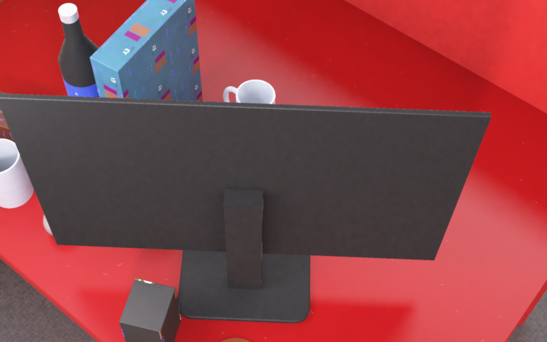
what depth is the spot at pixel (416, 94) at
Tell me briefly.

Maybe 160.7 centimeters.

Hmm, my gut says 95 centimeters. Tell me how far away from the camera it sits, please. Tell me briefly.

It's about 160.7 centimeters away.

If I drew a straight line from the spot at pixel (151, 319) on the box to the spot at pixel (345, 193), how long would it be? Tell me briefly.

Just about 34.5 centimeters.

